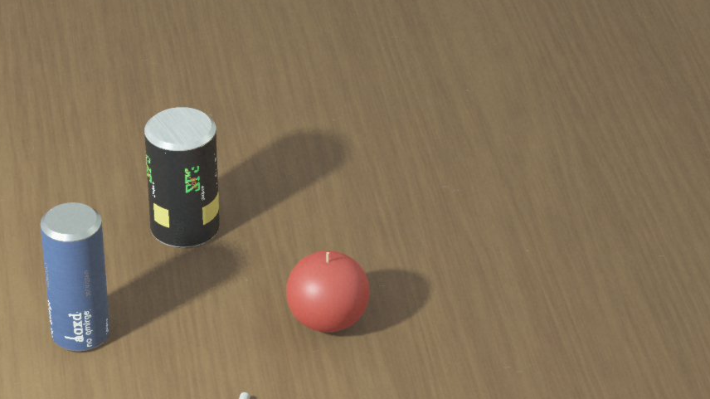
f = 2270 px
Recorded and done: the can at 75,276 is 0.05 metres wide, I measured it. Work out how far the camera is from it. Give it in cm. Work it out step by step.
True size = 5.0 cm (your figure)
Edges: (45, 279), (105, 274)
Size in pixels = sqrt((105 - 45)**2 + (279 - 274)**2) = 60 px
Distance from the camera = focal length * true size / size in pixels = 2270 * 5.0 / 60 = 189.2 cm
